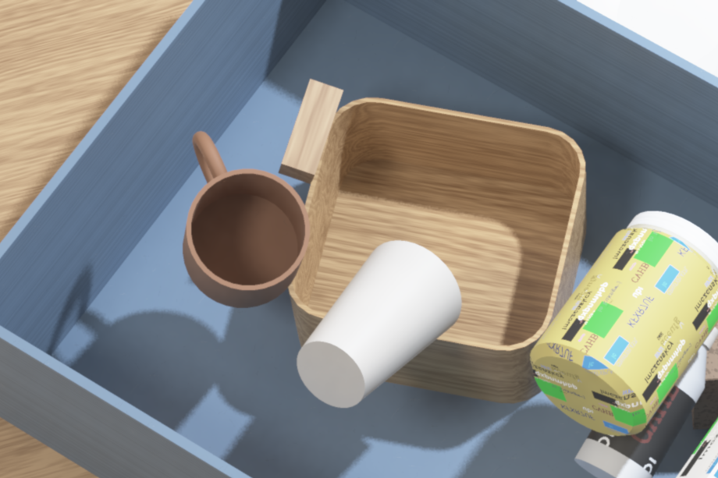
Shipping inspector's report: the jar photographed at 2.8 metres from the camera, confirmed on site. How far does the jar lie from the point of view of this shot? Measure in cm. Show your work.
Depth ≈ 280.0 cm (given)
Answer: 280.0 cm
